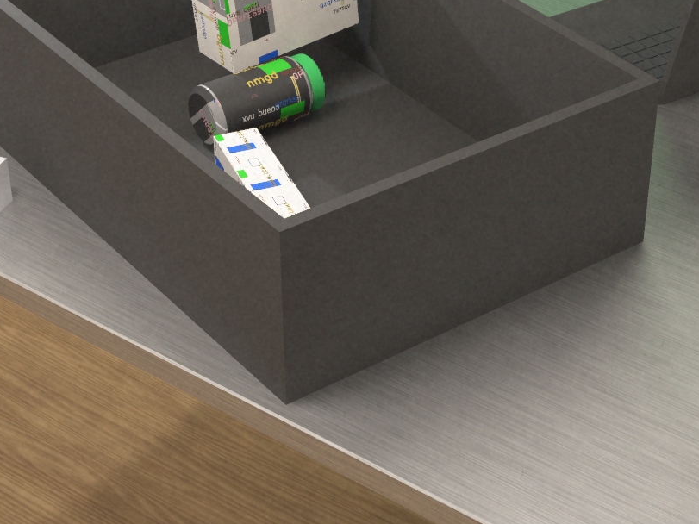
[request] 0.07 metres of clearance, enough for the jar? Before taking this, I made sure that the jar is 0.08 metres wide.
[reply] no
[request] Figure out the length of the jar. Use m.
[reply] 0.18 metres
